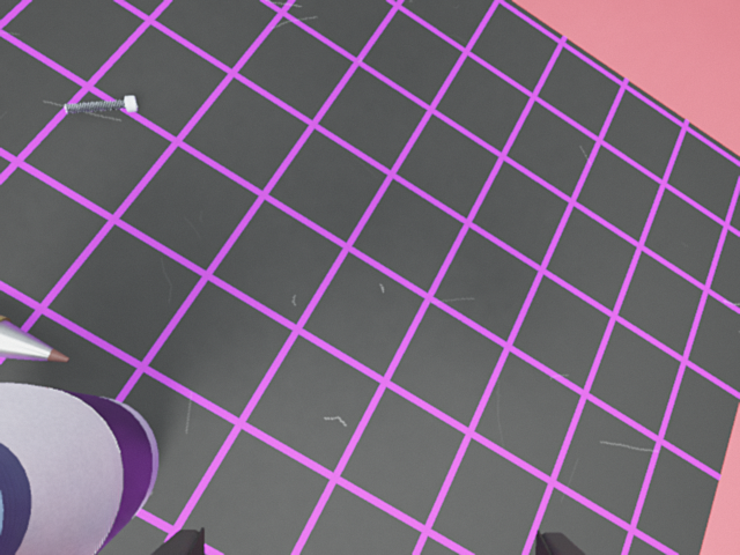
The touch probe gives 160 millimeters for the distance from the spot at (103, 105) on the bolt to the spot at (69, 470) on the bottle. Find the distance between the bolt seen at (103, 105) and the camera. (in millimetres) The depth is 216 millimeters.
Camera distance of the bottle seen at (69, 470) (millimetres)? 109 millimeters from the camera.
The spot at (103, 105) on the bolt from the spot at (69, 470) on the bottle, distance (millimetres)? Based on your figure, 160 millimeters.
